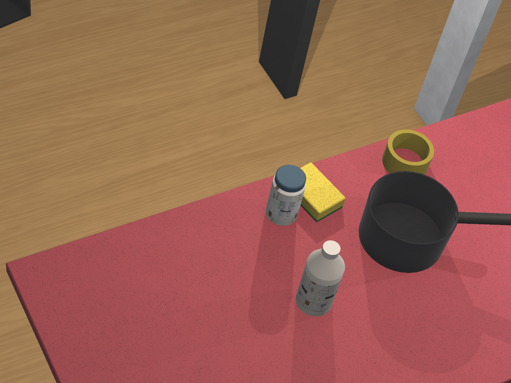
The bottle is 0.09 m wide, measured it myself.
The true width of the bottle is 0.09 m.
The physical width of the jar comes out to 0.08 m.
